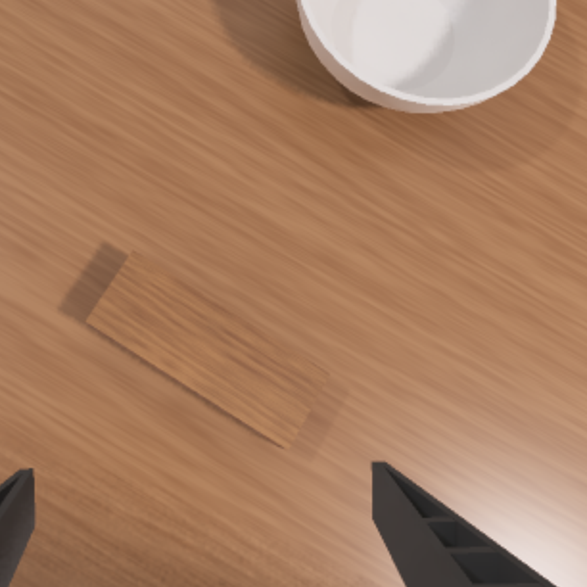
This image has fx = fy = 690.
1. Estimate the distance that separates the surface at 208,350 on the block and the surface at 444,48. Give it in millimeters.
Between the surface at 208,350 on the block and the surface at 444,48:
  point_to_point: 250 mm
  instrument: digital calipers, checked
It comes to 250 mm.
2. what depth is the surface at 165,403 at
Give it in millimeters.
The camera is 384 mm from the surface at 165,403.
